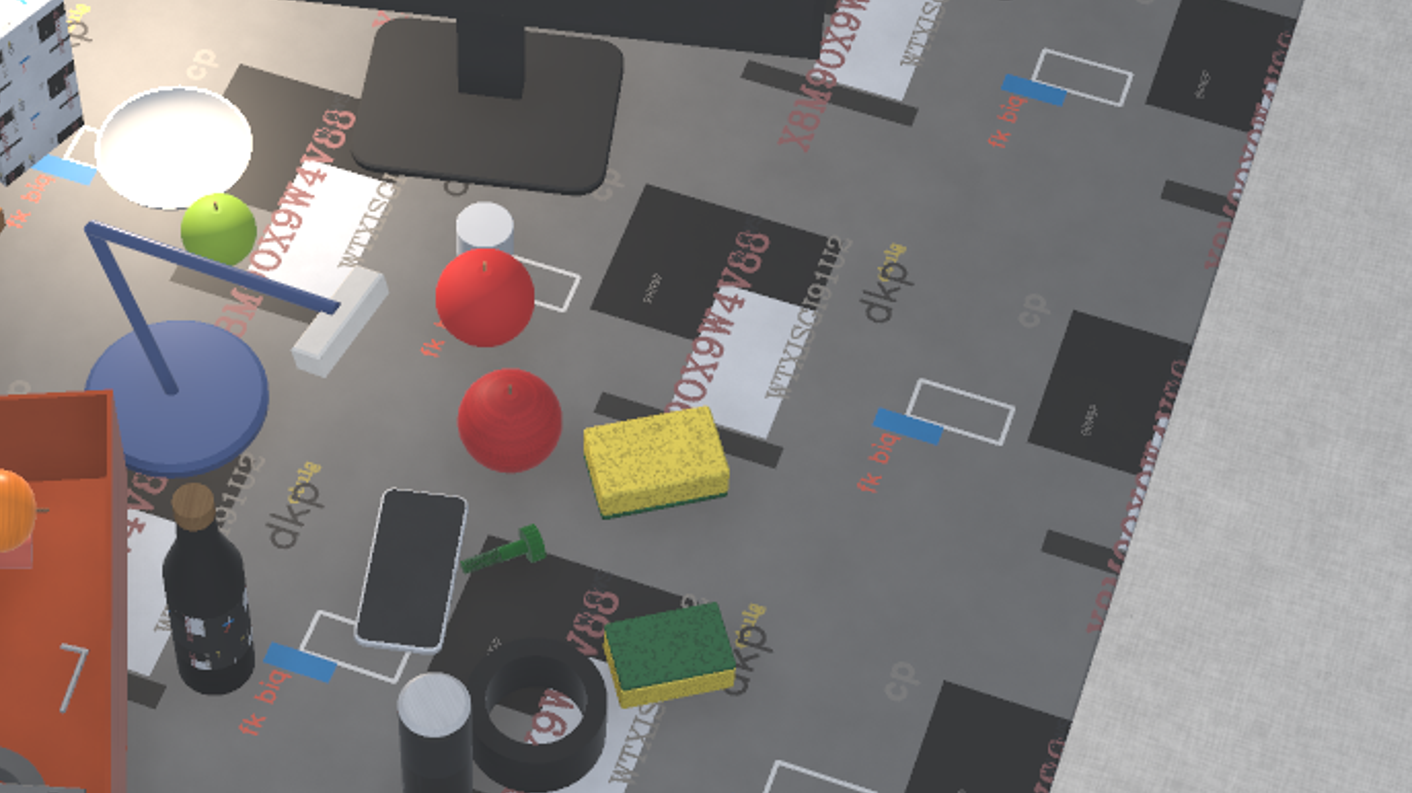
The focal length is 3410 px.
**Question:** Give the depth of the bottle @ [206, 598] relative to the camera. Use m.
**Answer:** 2.5 metres.

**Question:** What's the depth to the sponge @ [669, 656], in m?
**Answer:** 2.59 metres.

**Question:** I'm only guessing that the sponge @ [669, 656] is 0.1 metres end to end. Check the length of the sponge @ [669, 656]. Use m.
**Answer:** 0.09 metres.

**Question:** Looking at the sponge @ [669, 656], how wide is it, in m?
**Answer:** 0.07 metres.

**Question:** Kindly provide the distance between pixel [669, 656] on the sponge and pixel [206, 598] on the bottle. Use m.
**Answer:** 0.36 metres.

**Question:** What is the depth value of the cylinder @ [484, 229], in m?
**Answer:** 2.82 metres.

